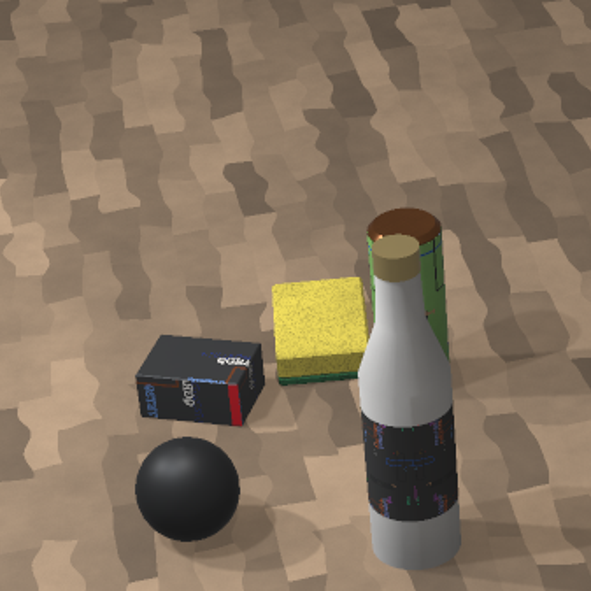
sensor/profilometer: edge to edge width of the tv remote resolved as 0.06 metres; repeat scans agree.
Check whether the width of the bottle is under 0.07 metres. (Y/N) Y
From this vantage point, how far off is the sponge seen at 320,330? 1.91 metres
